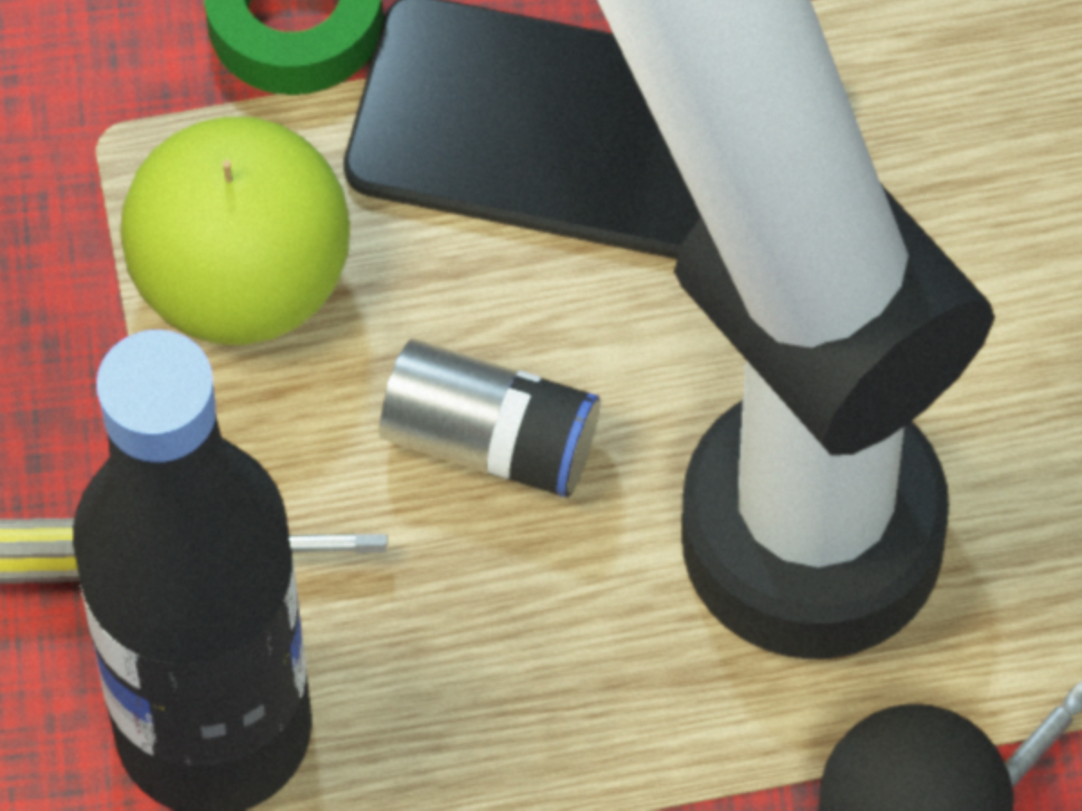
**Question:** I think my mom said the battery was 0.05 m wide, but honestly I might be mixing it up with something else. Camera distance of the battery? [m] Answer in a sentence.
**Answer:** The battery is at a depth of 1.54 m.

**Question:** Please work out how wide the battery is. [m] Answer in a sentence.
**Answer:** The true width of the battery is 0.03 m.

